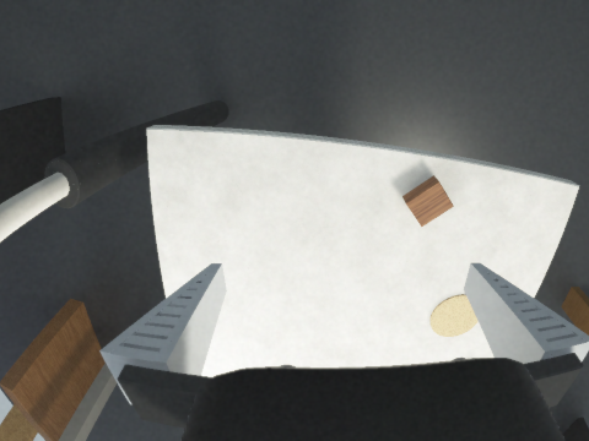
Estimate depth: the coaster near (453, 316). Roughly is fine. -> Roughly 0.51 m.
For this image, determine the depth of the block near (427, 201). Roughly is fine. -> 0.41 m from the camera.
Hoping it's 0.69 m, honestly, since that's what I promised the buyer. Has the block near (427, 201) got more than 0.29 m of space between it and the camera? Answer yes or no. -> yes
